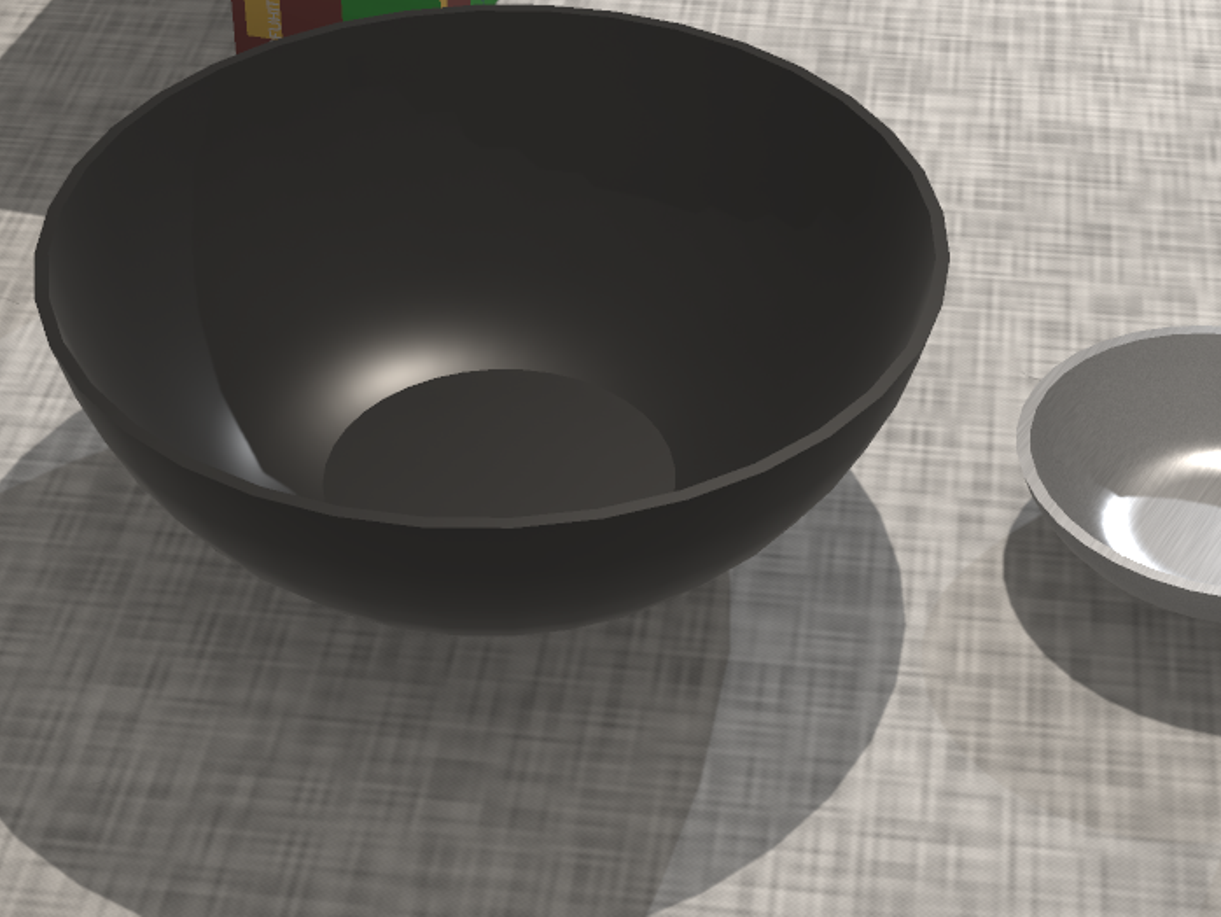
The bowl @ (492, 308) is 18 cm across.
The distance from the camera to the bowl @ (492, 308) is 69.1 cm.
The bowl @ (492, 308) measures 18 cm across.
